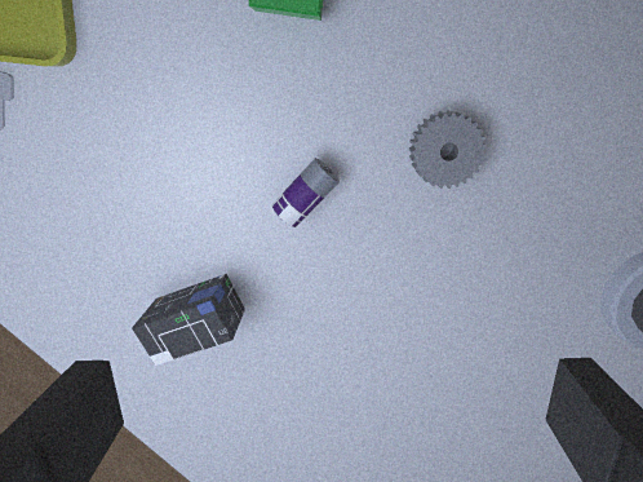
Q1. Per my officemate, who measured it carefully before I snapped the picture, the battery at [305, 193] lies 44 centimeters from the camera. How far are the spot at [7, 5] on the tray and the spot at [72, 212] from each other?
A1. 19.1 centimeters

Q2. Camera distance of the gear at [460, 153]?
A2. 42.9 centimeters

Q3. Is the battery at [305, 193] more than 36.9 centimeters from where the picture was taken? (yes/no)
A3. Yes

